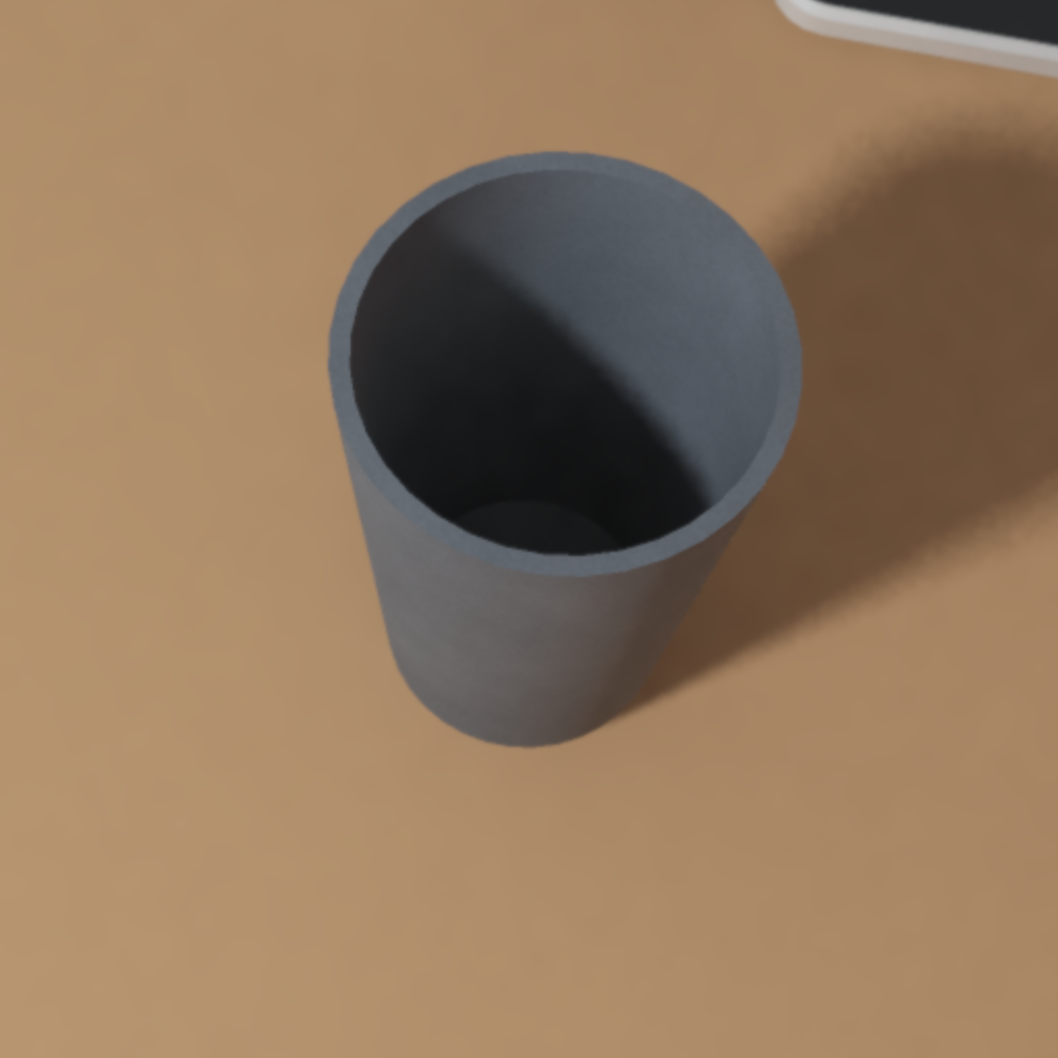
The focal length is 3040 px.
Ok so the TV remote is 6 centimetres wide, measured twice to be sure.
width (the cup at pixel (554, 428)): 6.3 centimetres
